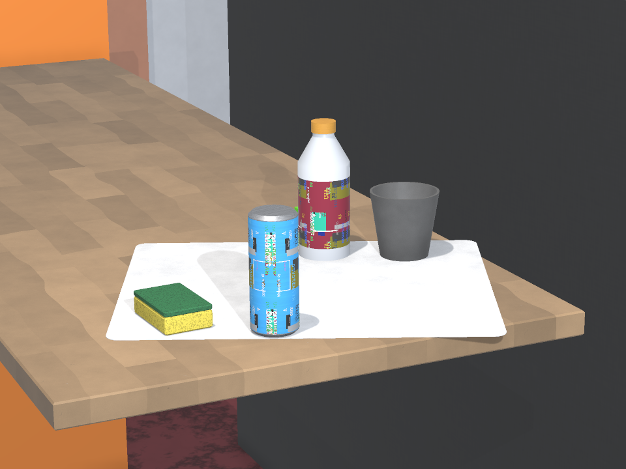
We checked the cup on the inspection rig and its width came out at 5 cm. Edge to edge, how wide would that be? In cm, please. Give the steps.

Real span = 5.0 cm (from the question)
Answer: 5.0 cm
